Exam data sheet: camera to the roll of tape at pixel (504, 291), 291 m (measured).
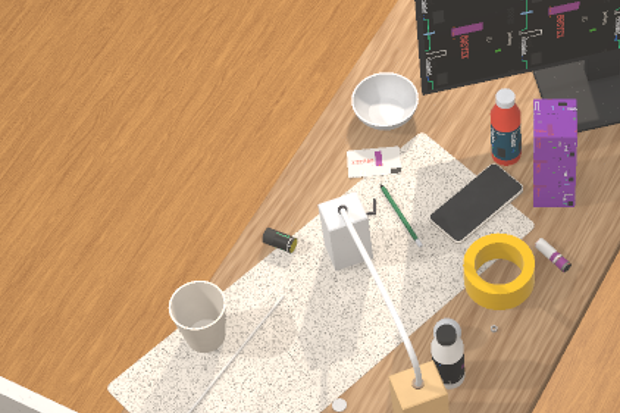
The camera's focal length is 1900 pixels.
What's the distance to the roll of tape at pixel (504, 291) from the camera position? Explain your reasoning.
291 m can't be right, so I'll go by the picture.
Real size ≈ 10.8 cm
Edge pixels: (463, 271), (534, 271)
Size in pixels = 534 - 463 = 71 px
Depth = focal length · real size / size in pixels = 1900 · 10.8 / 71 = 289.0 cm
